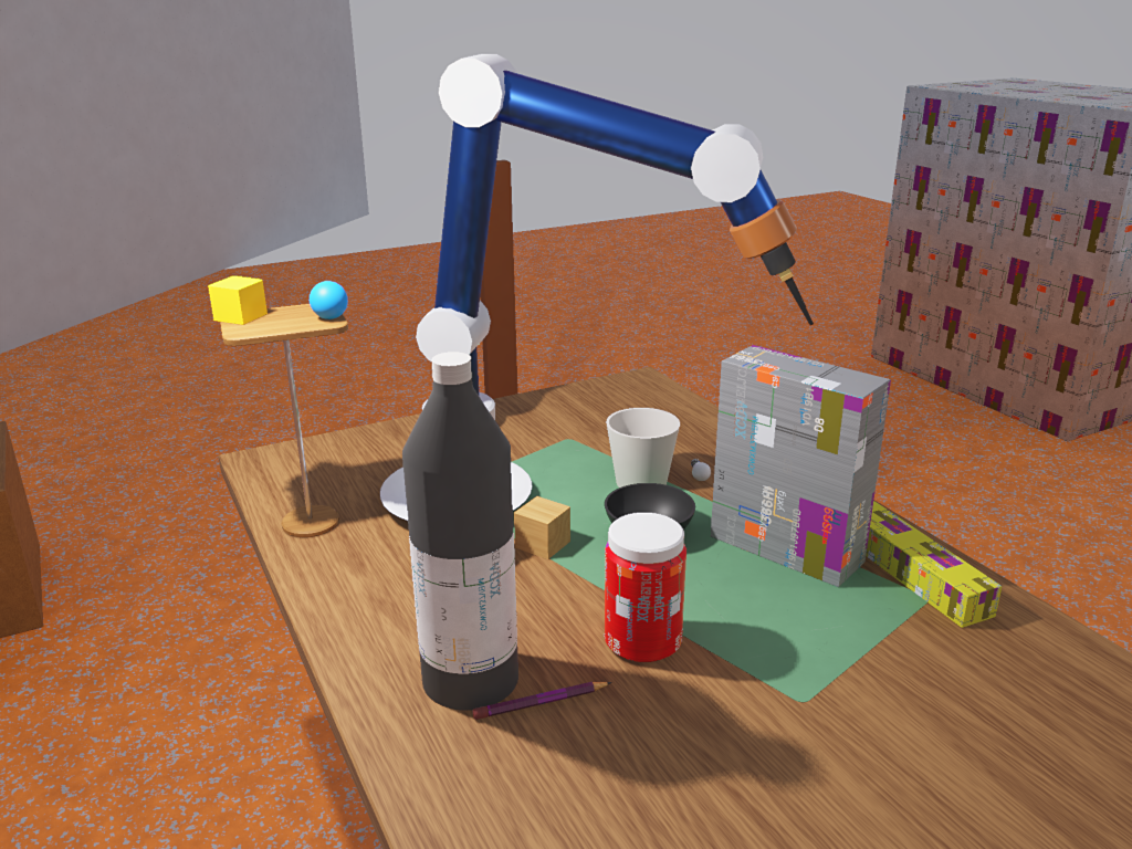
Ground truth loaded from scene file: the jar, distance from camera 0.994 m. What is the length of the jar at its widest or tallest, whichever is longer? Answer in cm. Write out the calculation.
Depth = 99.4 cm (from the question)
Edge pixels: (645, 513), (645, 661)
Size in the image = 661 - 513 = 148 px
Focal length ≈ 960 px
Real size = depth · size in the image / focal length = 99.4 · 148 / 960 = 15.3 cm
